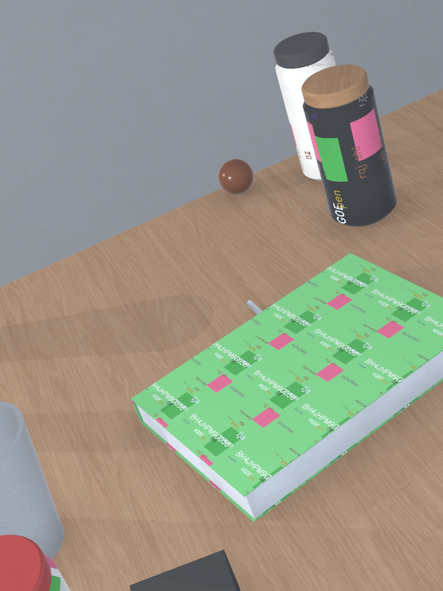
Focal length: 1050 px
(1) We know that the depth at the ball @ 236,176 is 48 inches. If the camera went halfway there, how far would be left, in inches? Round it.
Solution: 24 inches
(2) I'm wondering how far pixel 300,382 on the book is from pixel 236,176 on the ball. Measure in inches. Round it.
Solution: 15 inches
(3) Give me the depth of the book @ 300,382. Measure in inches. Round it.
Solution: 35 inches
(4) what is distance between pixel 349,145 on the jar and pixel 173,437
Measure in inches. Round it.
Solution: 14 inches
